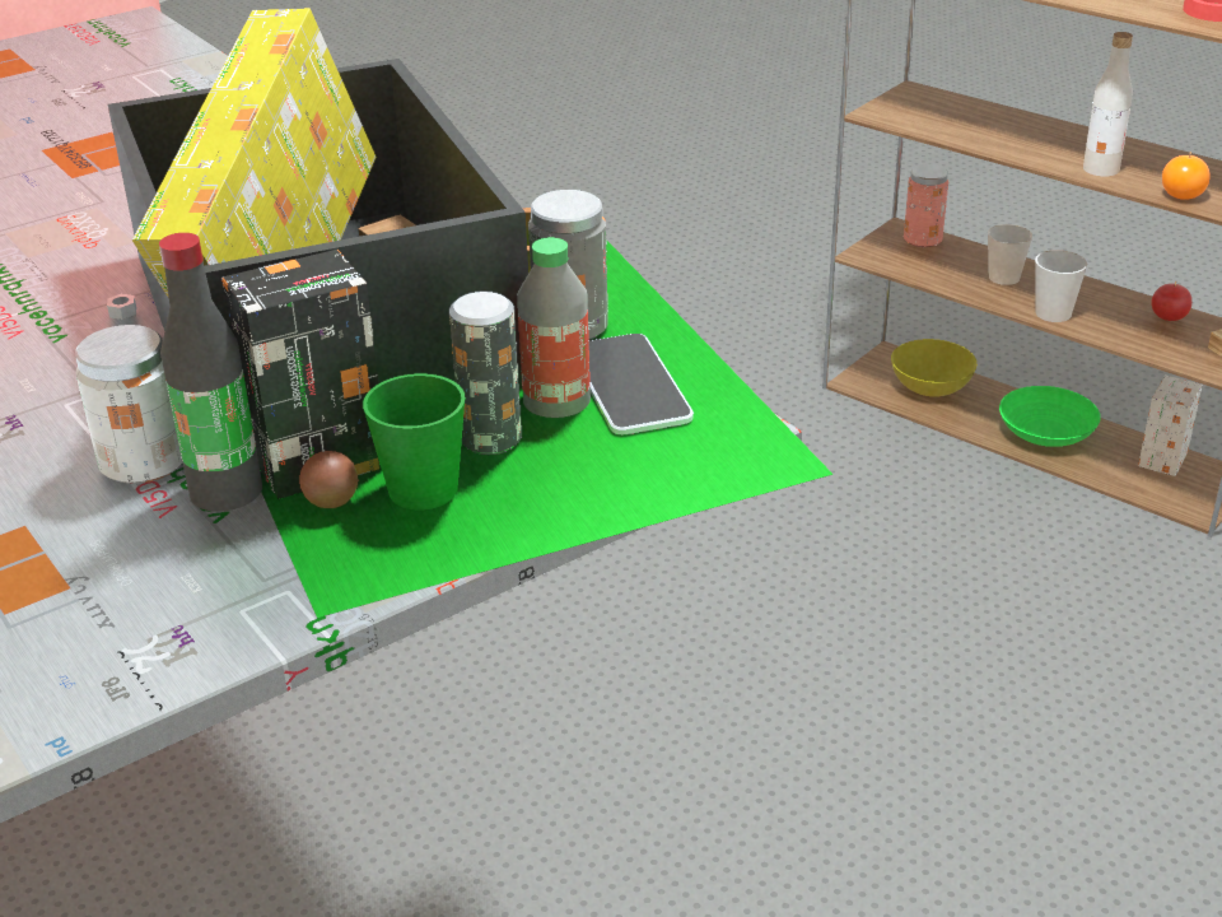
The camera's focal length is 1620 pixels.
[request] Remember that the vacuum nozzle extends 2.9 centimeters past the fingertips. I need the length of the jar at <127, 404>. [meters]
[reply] about 0.13 m
